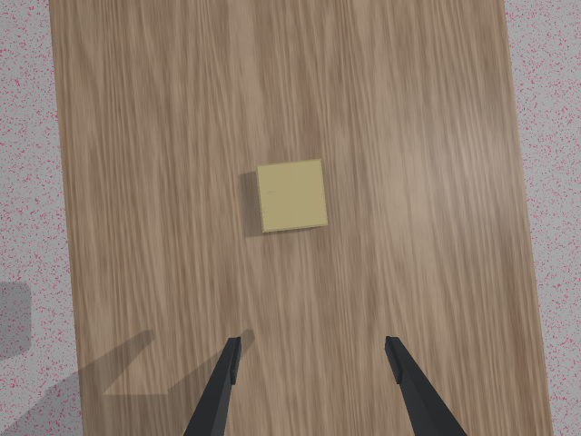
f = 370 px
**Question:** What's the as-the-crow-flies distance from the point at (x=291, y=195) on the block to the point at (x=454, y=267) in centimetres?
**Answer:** Around 13.5 cm.

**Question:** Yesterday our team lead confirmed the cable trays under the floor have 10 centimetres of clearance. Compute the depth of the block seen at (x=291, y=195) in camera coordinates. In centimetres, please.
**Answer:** Around 25.3 cm.

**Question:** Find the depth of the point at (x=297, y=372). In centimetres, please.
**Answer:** Around 27.3 cm.

